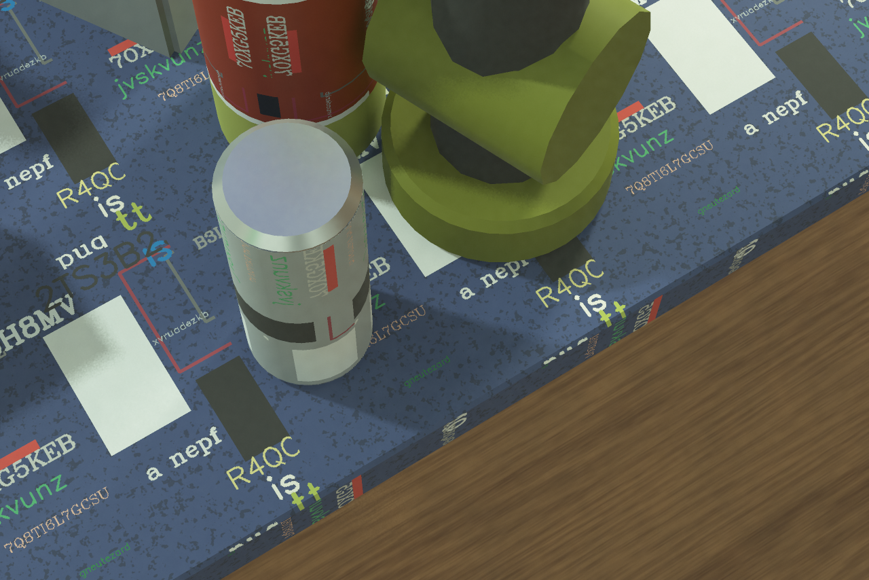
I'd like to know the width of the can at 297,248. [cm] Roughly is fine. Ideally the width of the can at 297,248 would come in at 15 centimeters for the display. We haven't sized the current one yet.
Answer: Roughly 5 centimeters.
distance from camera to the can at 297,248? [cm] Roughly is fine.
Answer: Close to 57 centimeters.
